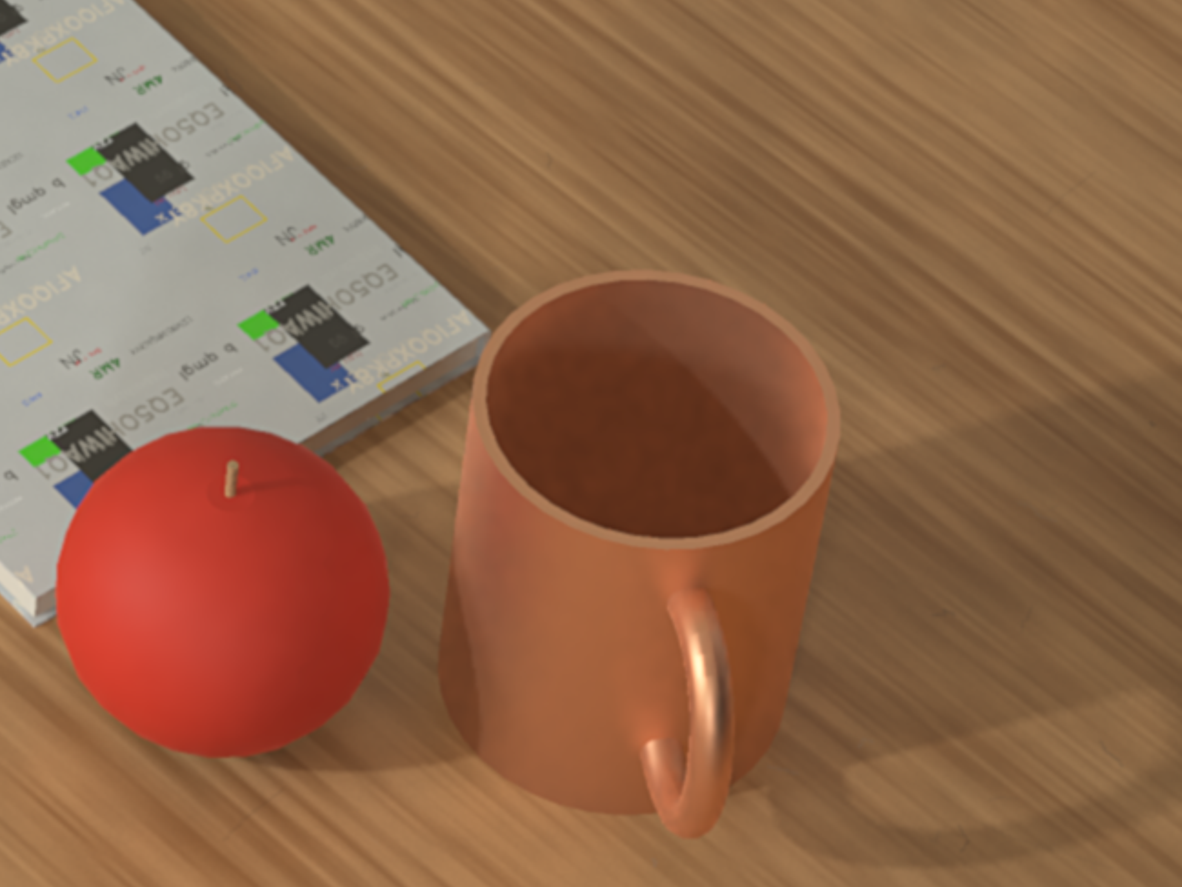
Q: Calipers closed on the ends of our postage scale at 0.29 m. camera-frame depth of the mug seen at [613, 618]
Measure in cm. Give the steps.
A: Real size ≈ 12.9 cm
Edges: (576, 808), (683, 275)
Size in the image = √((683 − 576)² + (808 − 275)²) = 544 px
Focal length ≈ 6050 px
Depth = focal length × real size ÷ size in the image = 6050 × 12.9 ÷ 544 = 143.5 cm
